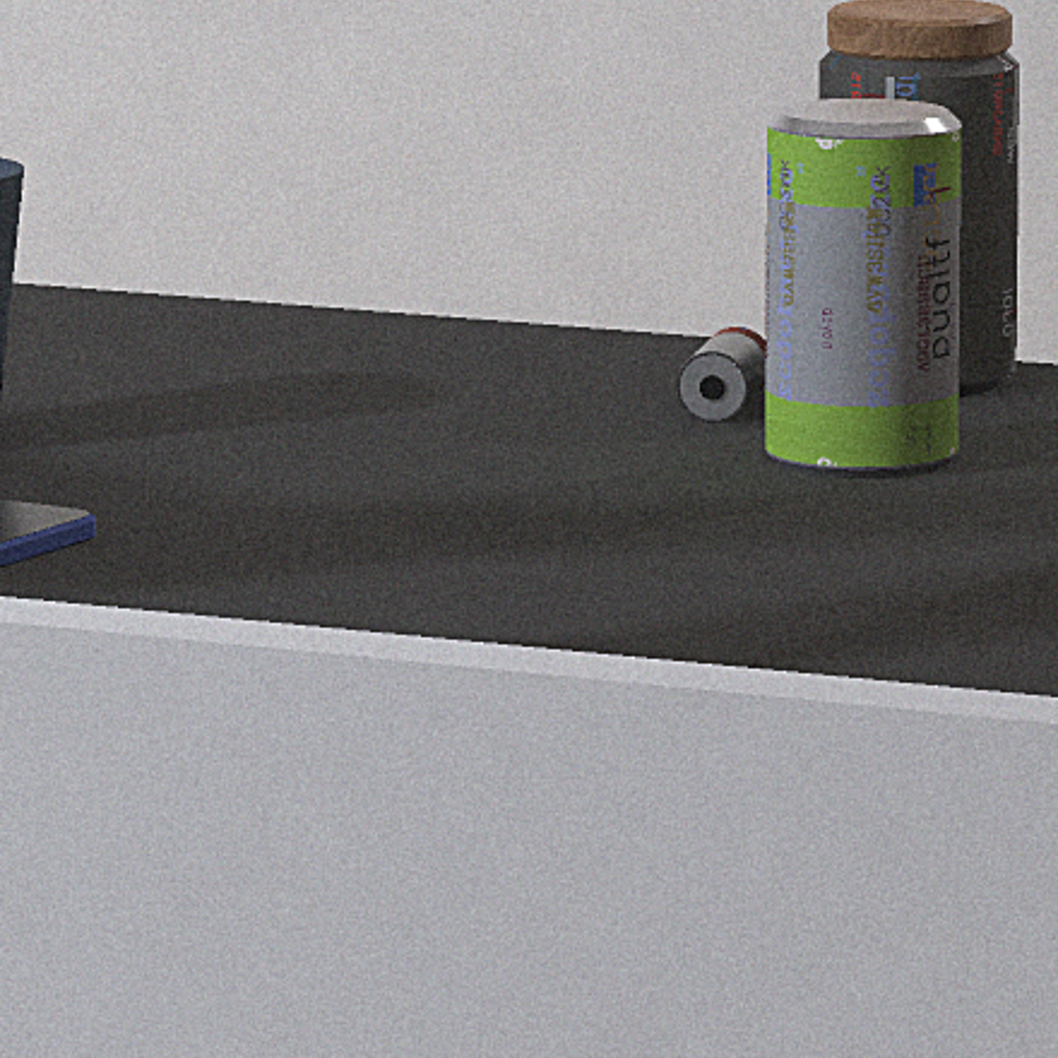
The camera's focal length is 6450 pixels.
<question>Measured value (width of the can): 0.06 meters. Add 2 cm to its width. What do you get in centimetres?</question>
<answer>8 cm</answer>
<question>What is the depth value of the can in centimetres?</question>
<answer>202 cm</answer>
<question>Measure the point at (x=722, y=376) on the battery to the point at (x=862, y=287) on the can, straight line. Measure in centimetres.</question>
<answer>11 cm</answer>
